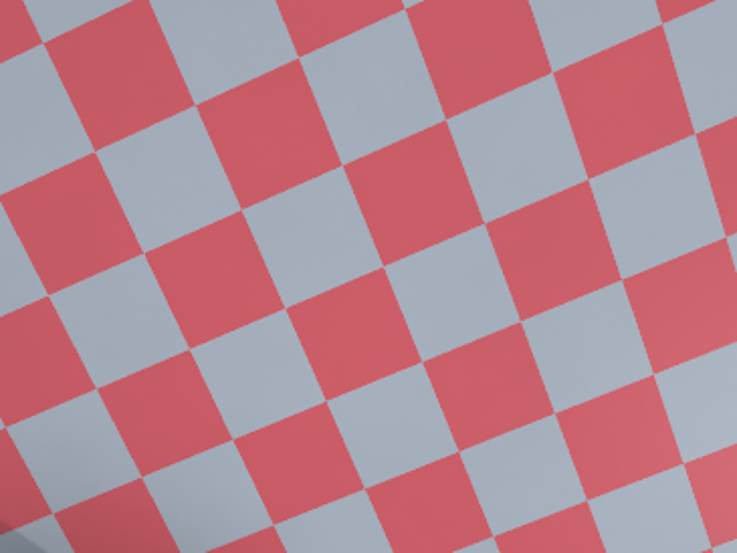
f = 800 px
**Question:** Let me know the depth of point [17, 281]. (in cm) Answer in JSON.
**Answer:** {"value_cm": 18.7}

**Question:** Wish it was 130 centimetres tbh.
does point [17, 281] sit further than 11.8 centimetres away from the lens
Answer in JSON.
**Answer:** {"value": true}

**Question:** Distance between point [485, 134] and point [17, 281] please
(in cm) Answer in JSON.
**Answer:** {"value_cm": 11.7}

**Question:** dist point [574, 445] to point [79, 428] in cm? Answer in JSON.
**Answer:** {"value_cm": 12.6}

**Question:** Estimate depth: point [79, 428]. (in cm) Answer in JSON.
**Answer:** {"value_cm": 19.4}

